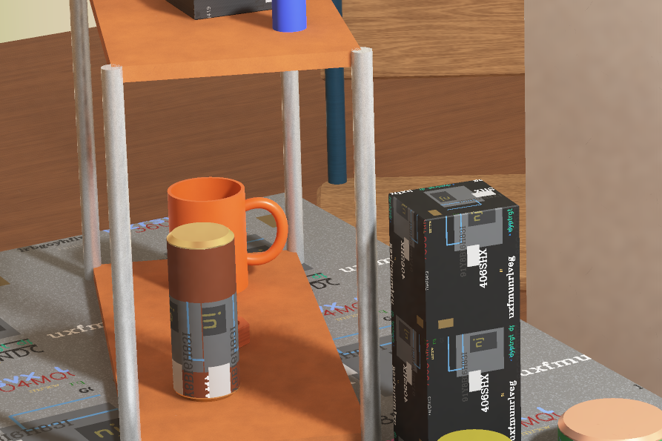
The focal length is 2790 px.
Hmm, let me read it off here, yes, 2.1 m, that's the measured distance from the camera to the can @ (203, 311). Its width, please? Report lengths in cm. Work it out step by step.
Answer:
Depth = 210.0 cm (from the question)
Edge pixels: (170, 313), (236, 310)
Size in pixels = sqrt((236 - 170)^2 + (313 - 310)^2) = 66 px
Physical size = depth * size in pixels / focal length = 210.0 * 66 / 2790 = 5.0 cm
